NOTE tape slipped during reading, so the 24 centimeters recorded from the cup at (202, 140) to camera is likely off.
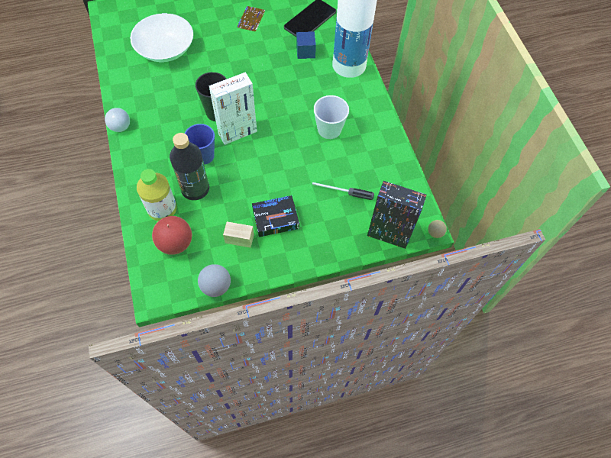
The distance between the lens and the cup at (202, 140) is 131.7 centimeters.
